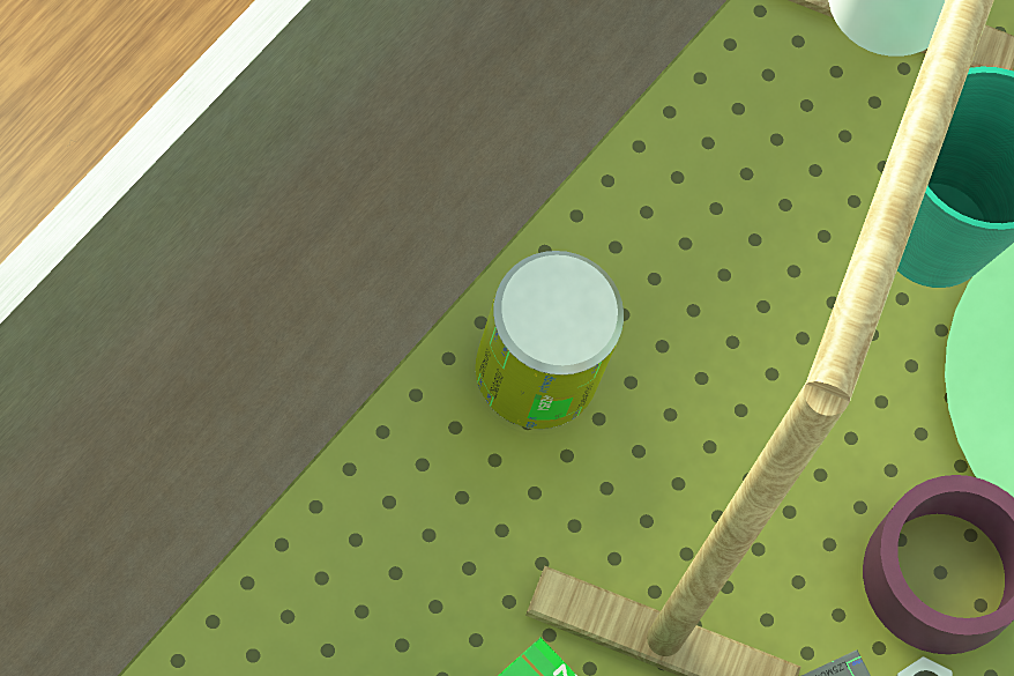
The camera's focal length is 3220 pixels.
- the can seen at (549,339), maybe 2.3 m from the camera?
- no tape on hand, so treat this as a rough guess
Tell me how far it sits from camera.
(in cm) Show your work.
Real span ≈ 7.2 cm
Opposite edges: (489, 314), (607, 365)
Span in pixels = sqrt((607 - 489)^2 + (365 - 314)^2) = 129 px
Distance = focal length * real span / span in pixels = 3220 * 7.2 / 129 = 179.7 cm
